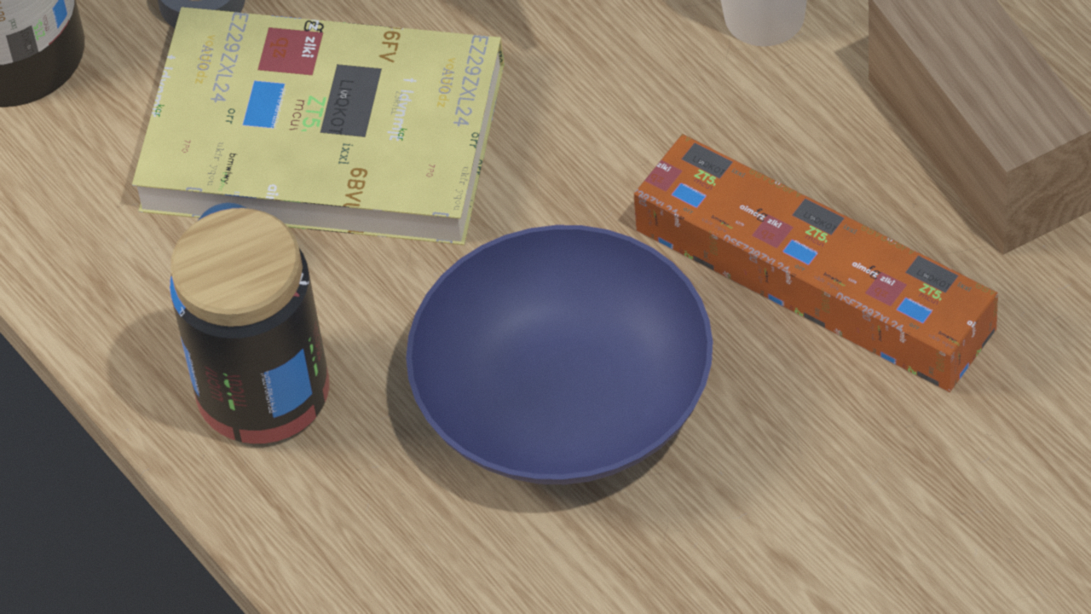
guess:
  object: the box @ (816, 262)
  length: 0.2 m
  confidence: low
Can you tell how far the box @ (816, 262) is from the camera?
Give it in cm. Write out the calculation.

Real size ~ 21.0 cm
Edges: (647, 176), (983, 347)
Size in the image = sqrt((983 - 647)**2 + (347 - 176)**2) = 377 px
Focal length ~ 4200 px
Distance = focal length * real size / size in the image = 4200 * 21.0 / 377 = 234.0 cm
